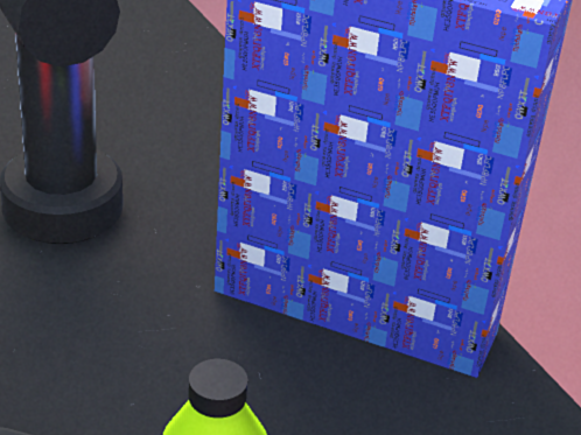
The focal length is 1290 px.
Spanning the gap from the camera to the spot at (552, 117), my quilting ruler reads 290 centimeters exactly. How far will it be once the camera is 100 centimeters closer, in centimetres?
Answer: 190 centimeters
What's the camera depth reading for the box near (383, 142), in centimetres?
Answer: 81.3 centimeters
